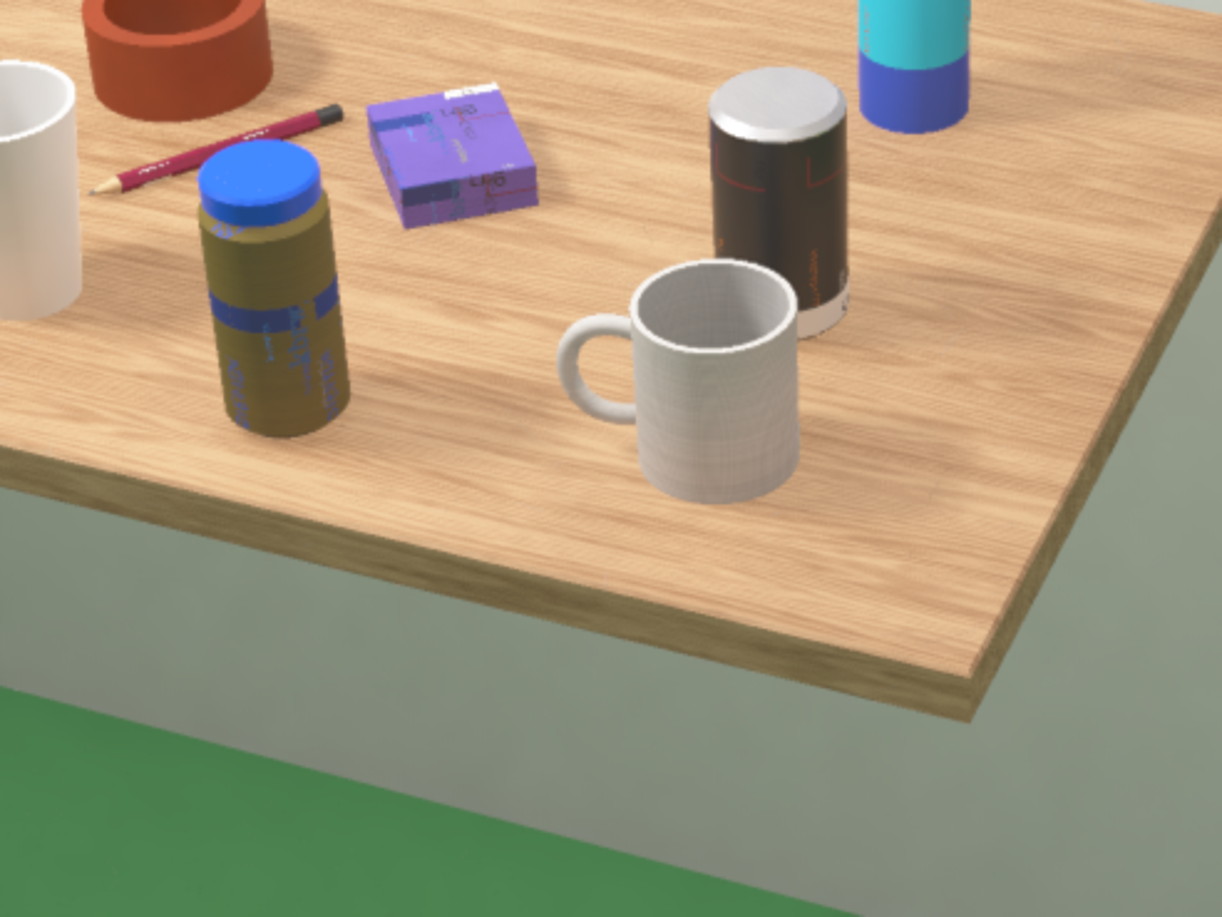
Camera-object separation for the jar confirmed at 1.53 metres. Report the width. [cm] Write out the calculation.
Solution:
Distance ≈ 153.0 cm (given)
Edges: (209, 298), (337, 280)
Apparent span = √((337 - 209)² + (298 - 280)²) = 129 px
Focal length ≈ 3330 px
True span = distance · apparent span / focal length = 153.0 · 129 / 3330 = 5.9 cm
